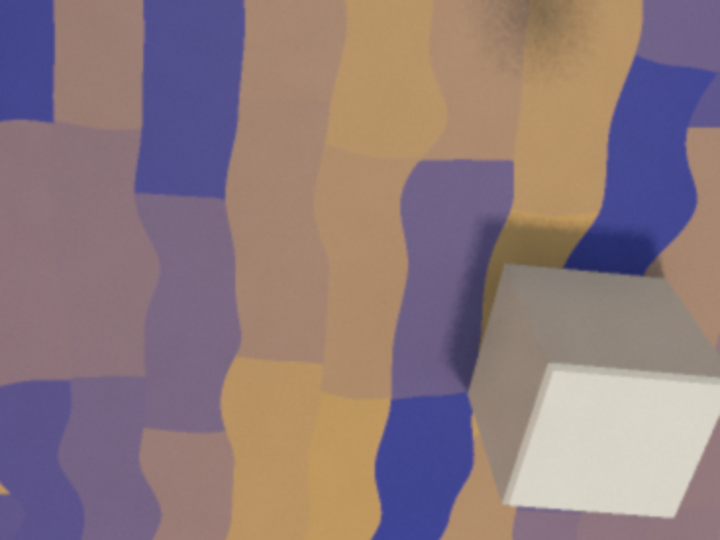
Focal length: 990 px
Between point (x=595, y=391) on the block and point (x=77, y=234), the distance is 0.1 meters.
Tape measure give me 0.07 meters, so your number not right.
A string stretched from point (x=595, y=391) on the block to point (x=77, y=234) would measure 0.07 meters.
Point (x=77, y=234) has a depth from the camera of 0.13 meters.
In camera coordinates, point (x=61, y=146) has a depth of 0.13 meters.
